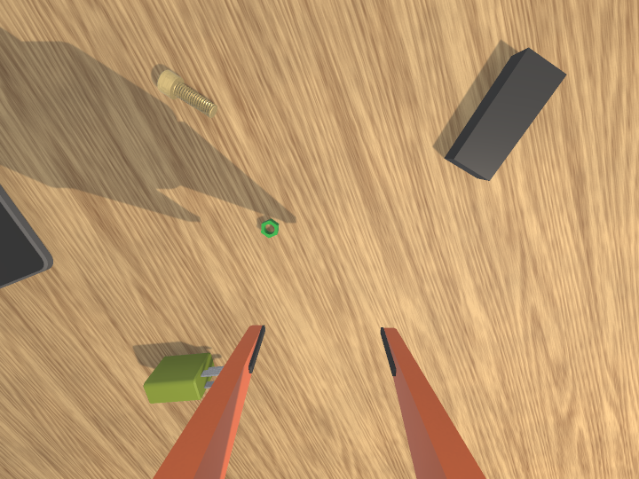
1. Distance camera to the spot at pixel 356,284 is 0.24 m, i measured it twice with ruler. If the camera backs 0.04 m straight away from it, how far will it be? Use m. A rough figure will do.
That comes to 0.28 m.
